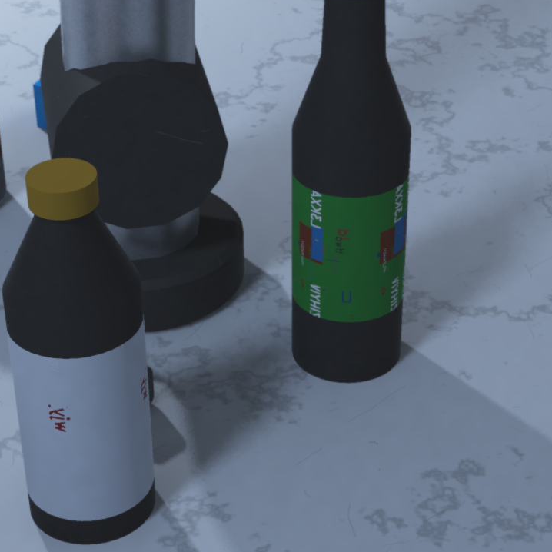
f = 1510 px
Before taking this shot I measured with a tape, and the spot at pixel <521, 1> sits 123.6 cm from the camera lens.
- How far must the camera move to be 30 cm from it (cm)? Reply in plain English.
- That would be 93.6 cm.
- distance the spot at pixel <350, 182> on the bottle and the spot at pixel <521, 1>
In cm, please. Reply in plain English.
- It comes to 55.1 cm.
